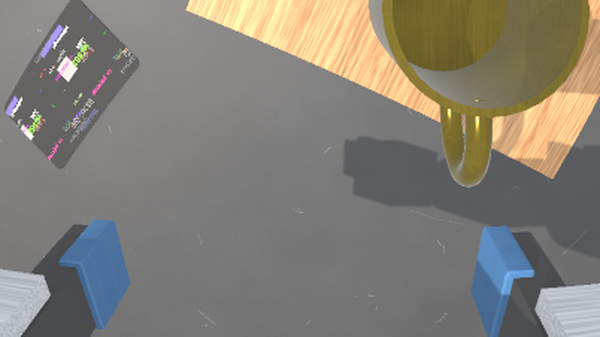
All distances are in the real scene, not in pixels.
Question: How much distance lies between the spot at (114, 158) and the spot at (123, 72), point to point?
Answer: 4.9 cm

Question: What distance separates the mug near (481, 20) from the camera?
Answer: I'd estimate 19.6 cm.

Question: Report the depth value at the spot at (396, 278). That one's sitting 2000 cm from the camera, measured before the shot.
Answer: 2000 cm can't be right. It looks like about 25.5 cm.

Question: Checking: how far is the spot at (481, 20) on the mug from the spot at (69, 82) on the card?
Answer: About 21.4 cm apart.

